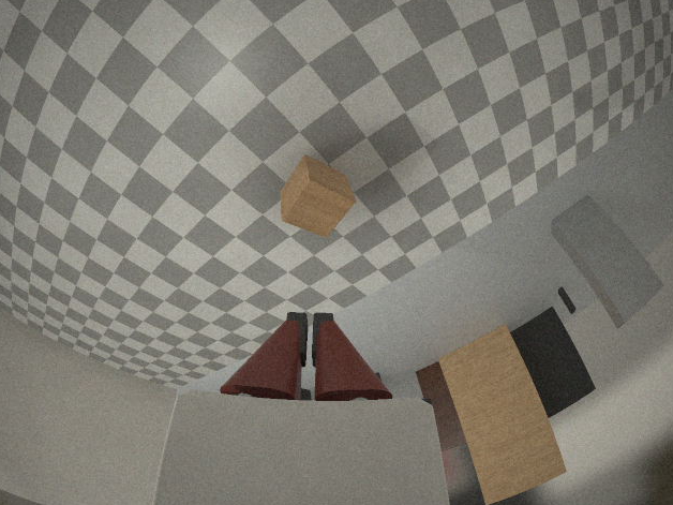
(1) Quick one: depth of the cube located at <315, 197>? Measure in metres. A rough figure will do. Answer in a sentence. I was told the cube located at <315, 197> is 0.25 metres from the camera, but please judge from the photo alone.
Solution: Measured from the camera, the cube located at <315, 197> is 0.17 metres away.
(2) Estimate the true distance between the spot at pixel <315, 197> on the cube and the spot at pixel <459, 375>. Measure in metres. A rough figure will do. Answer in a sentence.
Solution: A straight line from the spot at pixel <315, 197> on the cube to the spot at pixel <459, 375> would be 2.72 metres long.
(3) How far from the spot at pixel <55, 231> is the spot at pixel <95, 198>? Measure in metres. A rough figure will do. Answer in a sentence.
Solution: The Euclidean distance from the spot at pixel <95, 198> to the spot at pixel <55, 231> measures 0.07 metres.
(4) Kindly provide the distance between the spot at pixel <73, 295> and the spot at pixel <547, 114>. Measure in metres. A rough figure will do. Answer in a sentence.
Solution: The direct distance between the spot at pixel <73, 295> and the spot at pixel <547, 114> works out to 0.52 metres.
